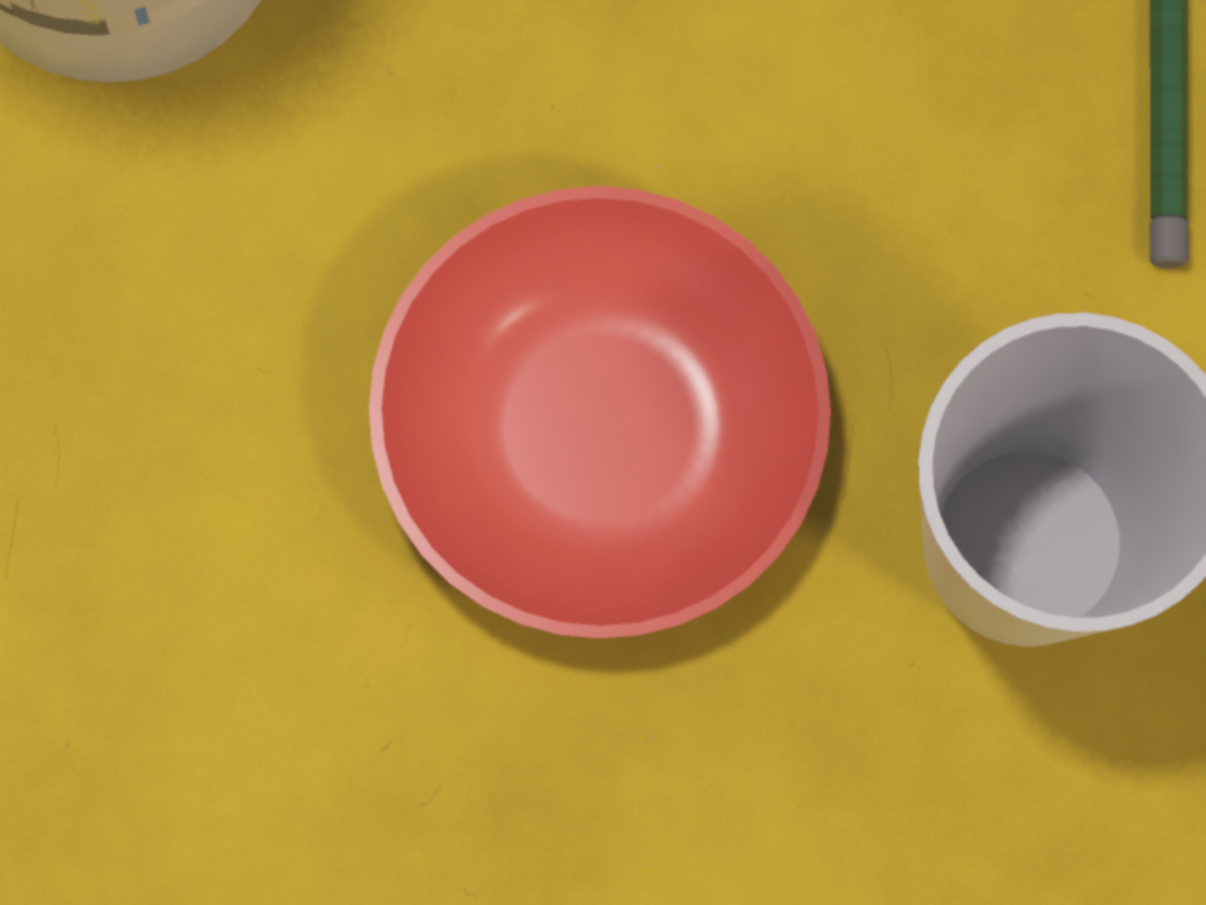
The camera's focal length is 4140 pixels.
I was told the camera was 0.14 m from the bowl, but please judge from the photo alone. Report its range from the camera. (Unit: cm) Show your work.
True span ≈ 11.1 cm
Edge pixels: (439, 251), (760, 572)
Span in pixels = √((760 − 439)² + (572 − 251)²) = 454 px
Depth = focal length × true span ÷ span in pixels = 4140 × 11.1 ÷ 454 = 101.2 cm
